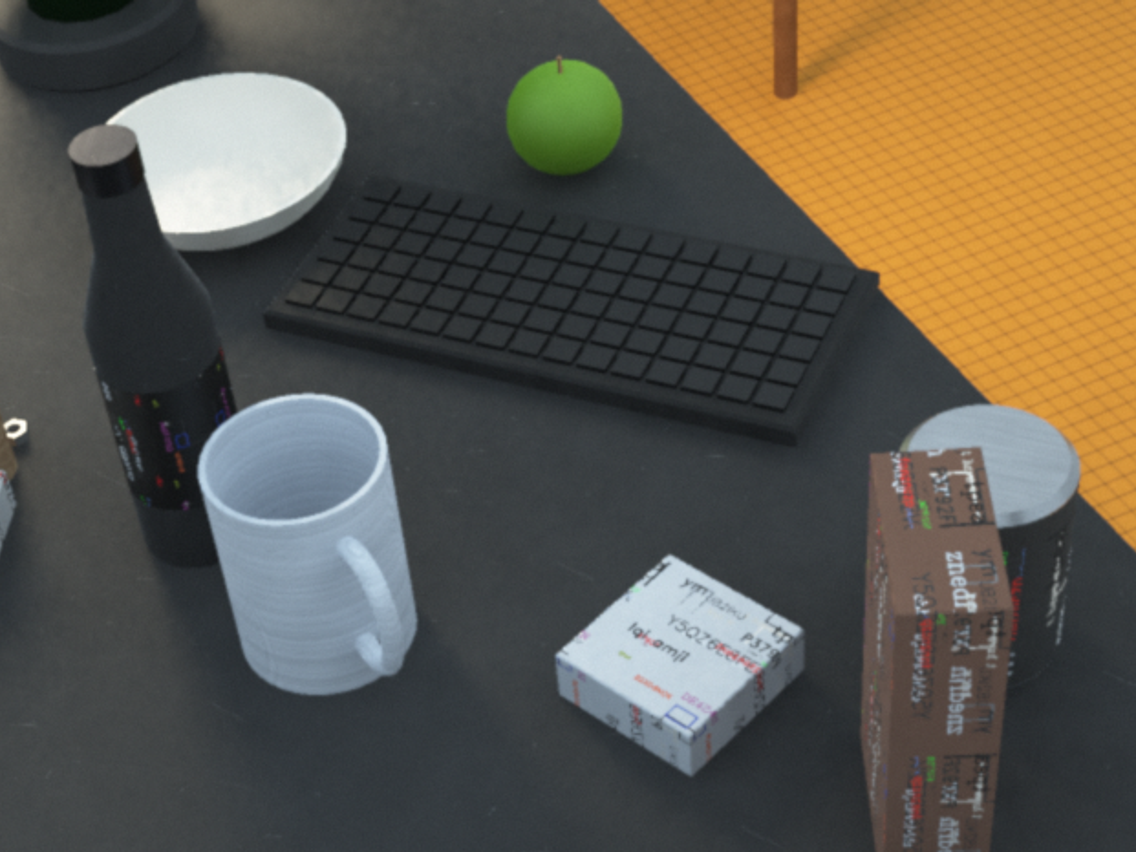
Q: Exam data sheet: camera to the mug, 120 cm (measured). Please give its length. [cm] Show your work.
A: Depth ~ 120.0 cm (given)
Edge pixels: (280, 397), (338, 691)
Apparent size = sqrt((338 - 280)**2 + (691 - 397)**2) = 300 px
Focal length ~ 2280 px
Actual size = depth * apparent size / focal length = 120.0 * 300 / 2280 = 15.8 cm
